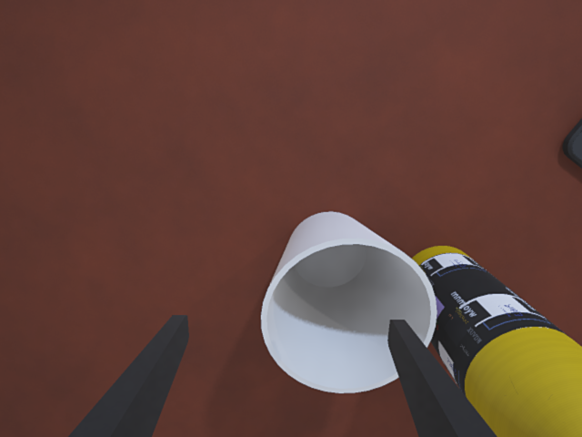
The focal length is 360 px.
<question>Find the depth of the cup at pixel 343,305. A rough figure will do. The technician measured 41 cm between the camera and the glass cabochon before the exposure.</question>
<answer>26 cm</answer>
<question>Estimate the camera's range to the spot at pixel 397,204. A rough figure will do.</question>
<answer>27 cm</answer>
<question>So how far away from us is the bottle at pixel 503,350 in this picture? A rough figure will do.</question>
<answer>17 cm</answer>
